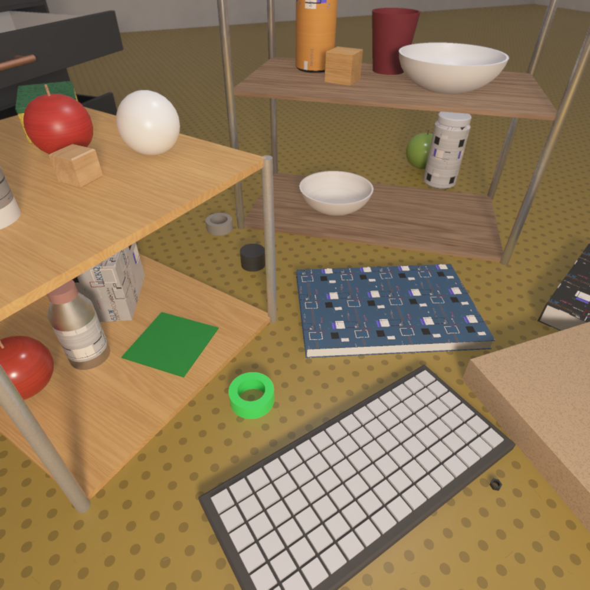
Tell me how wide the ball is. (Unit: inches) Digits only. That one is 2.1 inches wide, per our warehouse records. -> 2.1
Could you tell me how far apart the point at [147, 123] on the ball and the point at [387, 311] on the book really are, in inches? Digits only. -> 13.3
